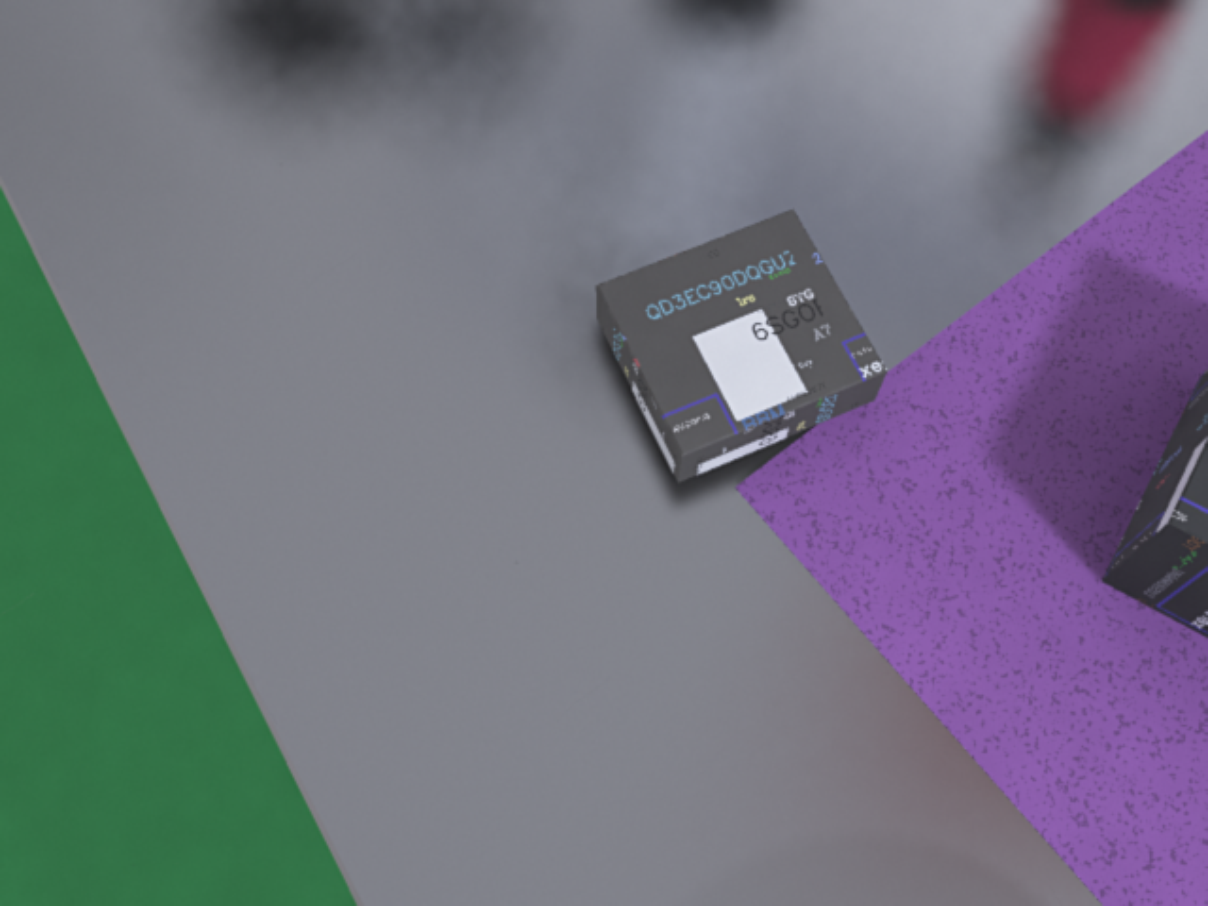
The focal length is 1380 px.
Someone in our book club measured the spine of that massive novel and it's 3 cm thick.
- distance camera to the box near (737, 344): 50 cm.
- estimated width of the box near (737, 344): 8 cm.
